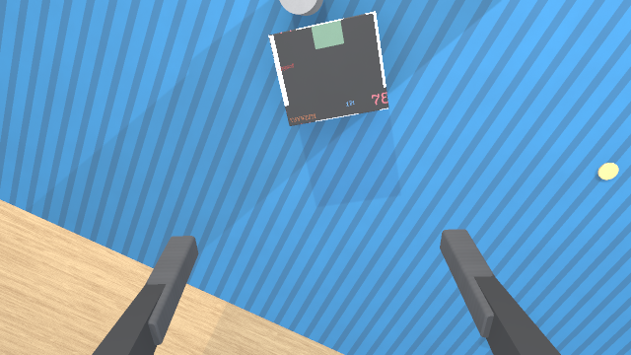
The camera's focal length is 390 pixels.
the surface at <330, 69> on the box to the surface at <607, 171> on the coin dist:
0.3 metres
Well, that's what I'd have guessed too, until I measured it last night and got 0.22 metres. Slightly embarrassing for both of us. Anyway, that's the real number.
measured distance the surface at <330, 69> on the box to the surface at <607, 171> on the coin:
0.22 metres
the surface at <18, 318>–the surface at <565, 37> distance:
1.58 metres
